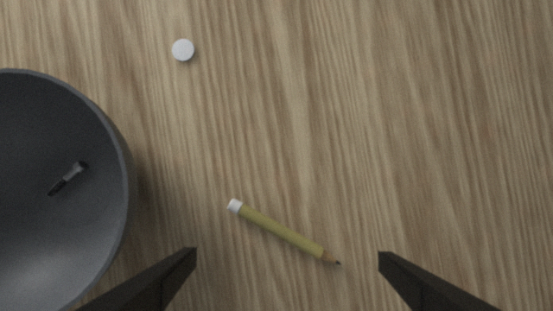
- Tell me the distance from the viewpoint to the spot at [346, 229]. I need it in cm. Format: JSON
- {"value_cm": 18.3}
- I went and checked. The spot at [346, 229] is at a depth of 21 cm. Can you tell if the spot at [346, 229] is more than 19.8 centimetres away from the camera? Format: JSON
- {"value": true}
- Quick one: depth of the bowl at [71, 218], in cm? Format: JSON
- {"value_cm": 21.7}
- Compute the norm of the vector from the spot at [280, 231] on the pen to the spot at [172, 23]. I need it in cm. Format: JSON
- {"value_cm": 23}
